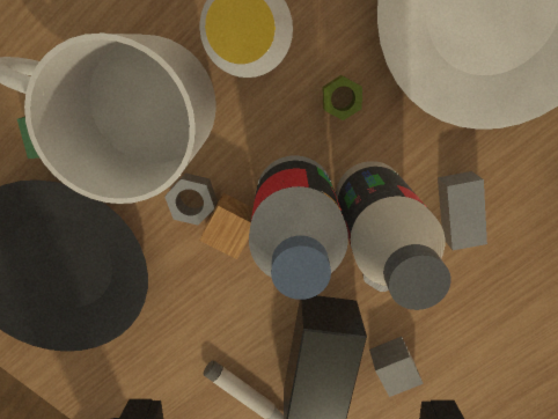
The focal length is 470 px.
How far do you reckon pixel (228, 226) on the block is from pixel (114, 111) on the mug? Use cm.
around 11.5 cm

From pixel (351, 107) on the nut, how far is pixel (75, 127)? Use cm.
around 18.3 cm

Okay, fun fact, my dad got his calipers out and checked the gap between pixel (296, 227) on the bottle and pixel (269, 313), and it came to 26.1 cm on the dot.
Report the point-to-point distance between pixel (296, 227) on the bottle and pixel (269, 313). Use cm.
26.1 cm

